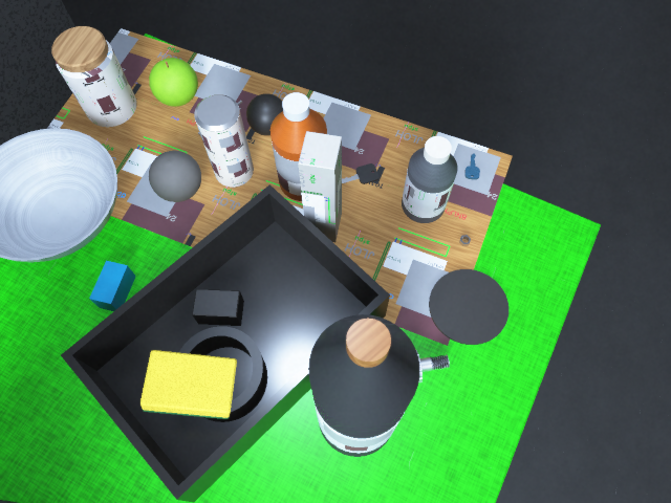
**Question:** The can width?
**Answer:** ~49 mm

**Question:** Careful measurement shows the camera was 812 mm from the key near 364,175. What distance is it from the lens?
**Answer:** 812 mm

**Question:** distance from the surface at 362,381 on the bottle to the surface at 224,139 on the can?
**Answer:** ~392 mm

